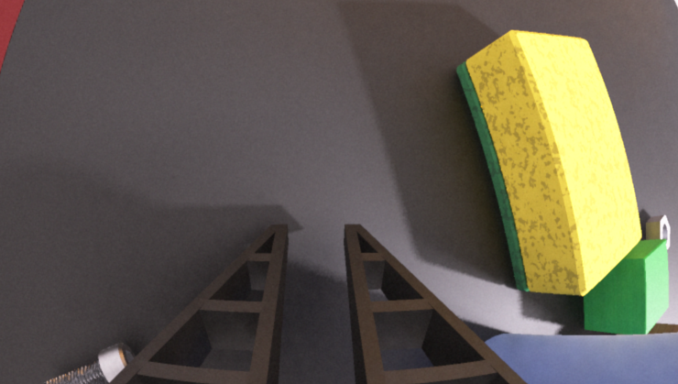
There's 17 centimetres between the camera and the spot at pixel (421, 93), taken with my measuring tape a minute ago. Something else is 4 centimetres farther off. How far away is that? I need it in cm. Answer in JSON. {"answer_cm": 21}
